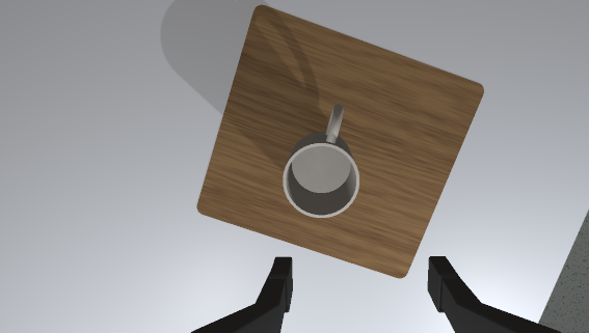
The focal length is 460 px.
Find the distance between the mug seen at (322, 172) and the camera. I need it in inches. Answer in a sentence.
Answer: The mug seen at (322, 172) sits 21 inches from the camera.
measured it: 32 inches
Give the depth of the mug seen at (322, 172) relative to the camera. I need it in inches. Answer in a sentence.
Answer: In camera coordinates, the mug seen at (322, 172) has a depth of 32 inches.
